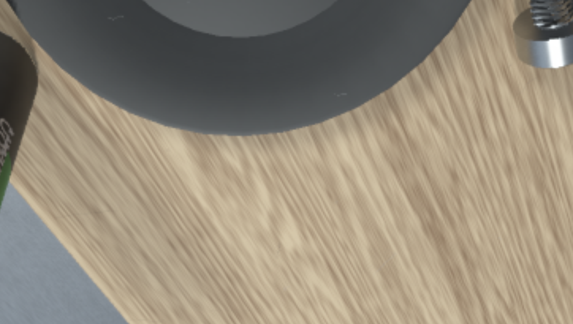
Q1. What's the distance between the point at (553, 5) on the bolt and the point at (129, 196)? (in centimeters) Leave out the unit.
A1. 24

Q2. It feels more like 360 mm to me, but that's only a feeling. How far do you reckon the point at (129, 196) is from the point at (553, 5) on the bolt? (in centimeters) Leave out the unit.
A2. 24

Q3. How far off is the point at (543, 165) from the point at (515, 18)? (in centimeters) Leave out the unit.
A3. 9.6

